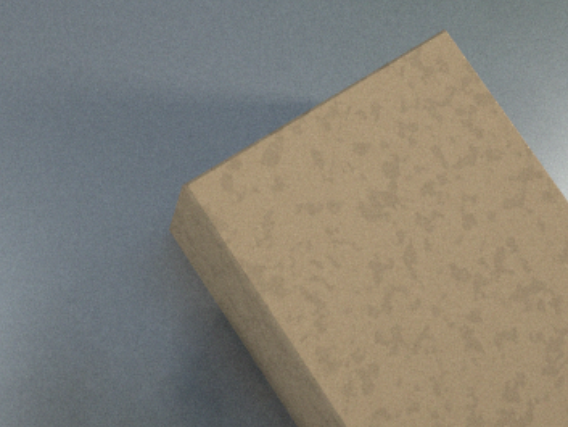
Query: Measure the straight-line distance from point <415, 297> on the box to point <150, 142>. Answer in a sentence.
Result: Taking depth into account, point <415, 297> on the box and point <150, 142> are 0.097 m apart.
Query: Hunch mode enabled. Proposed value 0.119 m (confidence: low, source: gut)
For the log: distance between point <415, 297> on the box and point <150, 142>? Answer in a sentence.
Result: Taking depth into account, point <415, 297> on the box and point <150, 142> are 0.097 m apart.
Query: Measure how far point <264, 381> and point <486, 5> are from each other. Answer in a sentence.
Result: The direct distance between point <264, 381> and point <486, 5> works out to 0.159 m.
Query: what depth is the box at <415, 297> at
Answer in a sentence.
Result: In camera coordinates, the box at <415, 297> has a depth of 0.144 m.
